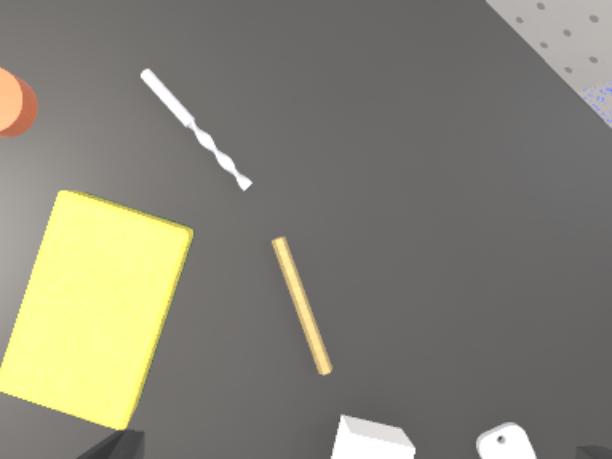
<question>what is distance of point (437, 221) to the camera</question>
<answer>The camera sees point (437, 221) at a depth of 24.7 cm.</answer>
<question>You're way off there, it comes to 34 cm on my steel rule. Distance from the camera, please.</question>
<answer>The distance between the lens and point (437, 221) is 34 cm.</answer>
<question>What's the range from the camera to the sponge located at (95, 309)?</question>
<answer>The sponge located at (95, 309) is at a depth of 27.1 cm.</answer>
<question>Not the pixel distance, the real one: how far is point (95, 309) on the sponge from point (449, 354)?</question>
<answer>The direct distance between point (95, 309) on the sponge and point (449, 354) works out to 22.9 cm.</answer>
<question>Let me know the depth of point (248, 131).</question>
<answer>The distance from the camera to point (248, 131) is 32 cm.</answer>
